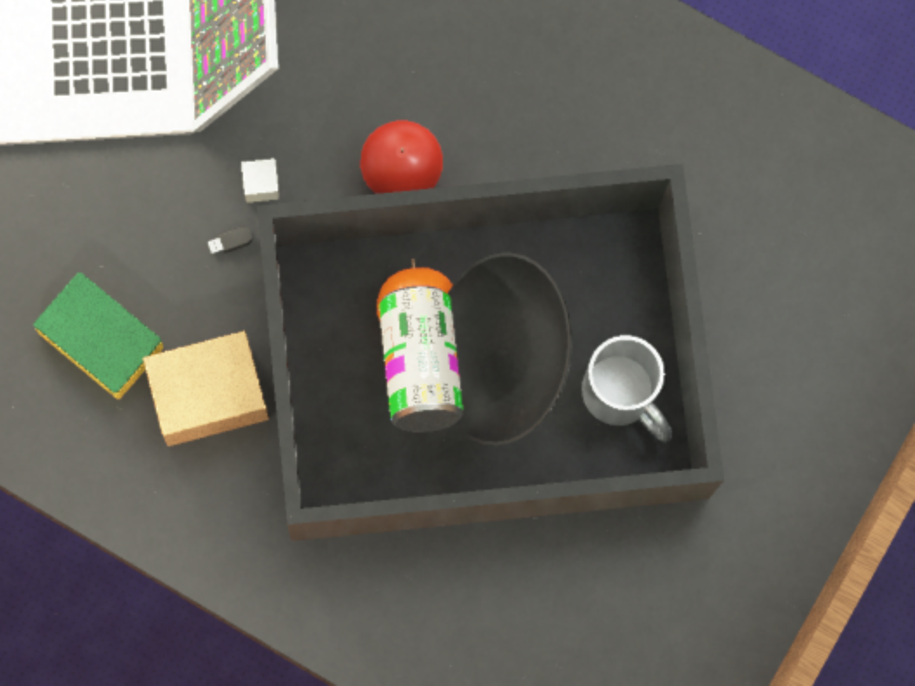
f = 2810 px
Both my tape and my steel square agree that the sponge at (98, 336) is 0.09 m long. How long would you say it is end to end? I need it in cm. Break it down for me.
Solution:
True size ≈ 9.0 cm (from the question)
So the length is 9.0 cm.
